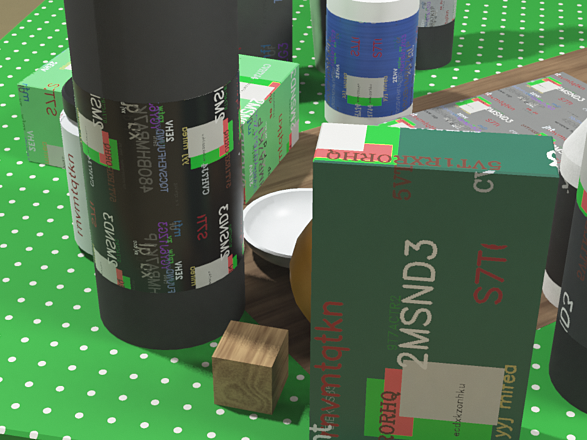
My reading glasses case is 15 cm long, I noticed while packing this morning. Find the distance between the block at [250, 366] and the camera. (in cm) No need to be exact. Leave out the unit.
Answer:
55
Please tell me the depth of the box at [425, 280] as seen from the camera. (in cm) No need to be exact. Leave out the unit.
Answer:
48
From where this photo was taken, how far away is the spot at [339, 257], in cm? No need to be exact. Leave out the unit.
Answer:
48
